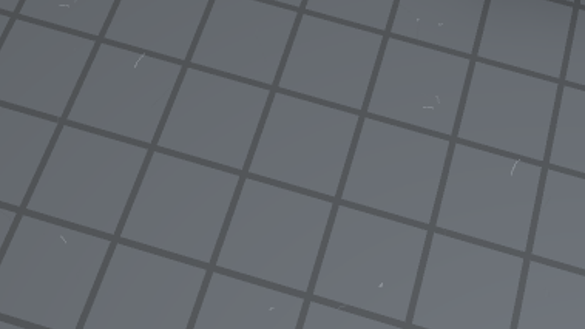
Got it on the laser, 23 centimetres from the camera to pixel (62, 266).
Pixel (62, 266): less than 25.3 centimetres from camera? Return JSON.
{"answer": true}

